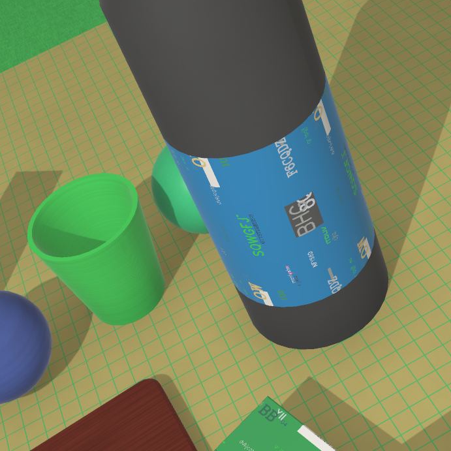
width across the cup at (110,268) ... 6.2 centimeters
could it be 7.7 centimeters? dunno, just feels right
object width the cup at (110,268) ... 6.2 centimeters
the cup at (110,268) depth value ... 56.3 centimeters
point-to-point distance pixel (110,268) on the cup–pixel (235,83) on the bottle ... 18.7 centimeters
